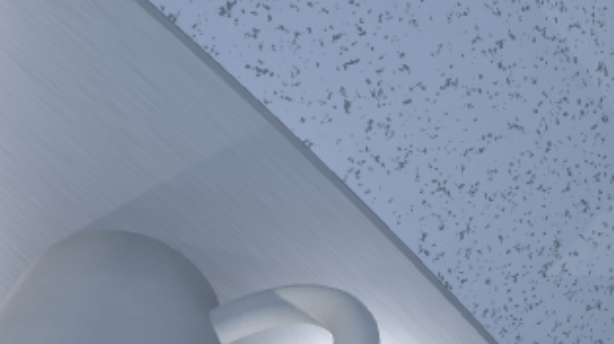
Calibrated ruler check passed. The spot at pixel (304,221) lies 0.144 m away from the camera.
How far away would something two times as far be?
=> 0.288 m
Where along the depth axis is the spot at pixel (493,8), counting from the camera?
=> approx. 0.822 m
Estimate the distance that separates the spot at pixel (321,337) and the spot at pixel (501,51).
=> approx. 0.774 m
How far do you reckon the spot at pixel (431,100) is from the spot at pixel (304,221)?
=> approx. 0.725 m
